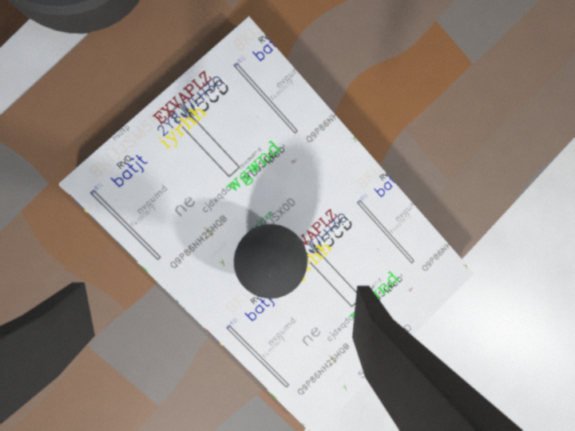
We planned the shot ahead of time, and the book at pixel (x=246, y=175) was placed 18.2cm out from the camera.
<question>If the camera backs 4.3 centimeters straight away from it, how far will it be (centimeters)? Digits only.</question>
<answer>22.5</answer>
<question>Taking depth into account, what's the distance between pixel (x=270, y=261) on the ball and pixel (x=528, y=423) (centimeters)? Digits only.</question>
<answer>24.1</answer>
